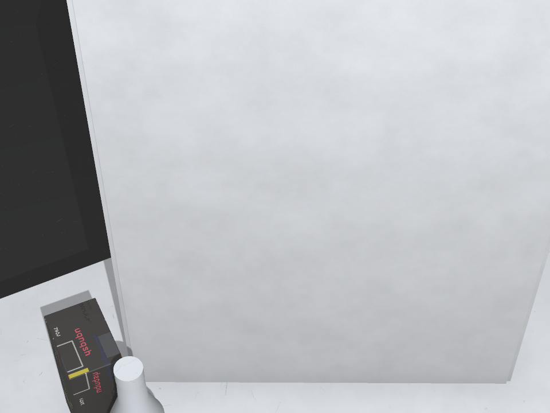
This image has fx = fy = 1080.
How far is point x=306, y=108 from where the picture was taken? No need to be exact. Around 1m.
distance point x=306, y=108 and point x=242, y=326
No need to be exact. Roughly 0.35m in a straight line.
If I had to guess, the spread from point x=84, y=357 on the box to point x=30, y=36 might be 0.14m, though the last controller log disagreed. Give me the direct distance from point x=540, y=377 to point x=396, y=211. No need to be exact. Looks like 0.38m.
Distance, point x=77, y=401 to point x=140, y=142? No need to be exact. Somewhere around 0.32m.
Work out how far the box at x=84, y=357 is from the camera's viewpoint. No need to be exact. 1.16m.
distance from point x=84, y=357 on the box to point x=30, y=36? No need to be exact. Roughly 1.88m in a straight line.
